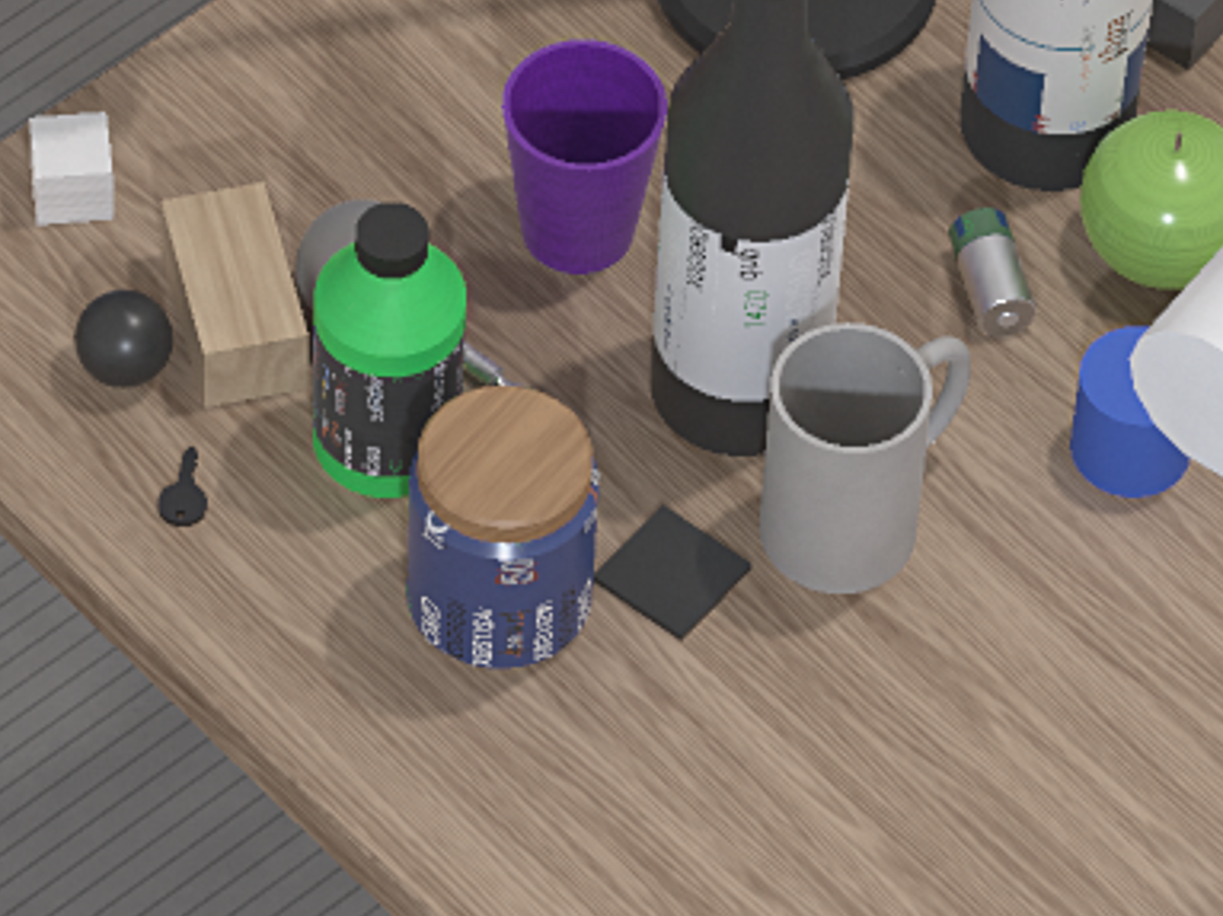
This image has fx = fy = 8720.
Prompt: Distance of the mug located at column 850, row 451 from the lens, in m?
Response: 3.55 m.

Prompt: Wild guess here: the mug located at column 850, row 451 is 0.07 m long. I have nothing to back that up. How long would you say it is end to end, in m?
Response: 0.11 m.

